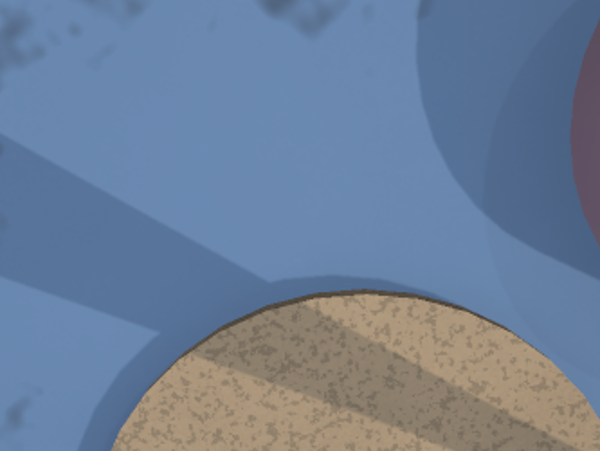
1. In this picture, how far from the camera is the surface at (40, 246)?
About 106 millimetres
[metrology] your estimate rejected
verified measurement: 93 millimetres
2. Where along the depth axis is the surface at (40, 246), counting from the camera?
93 millimetres
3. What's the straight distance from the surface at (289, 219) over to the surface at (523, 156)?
About 33 millimetres
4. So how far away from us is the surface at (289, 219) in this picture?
About 92 millimetres
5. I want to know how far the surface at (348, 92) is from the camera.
About 90 millimetres
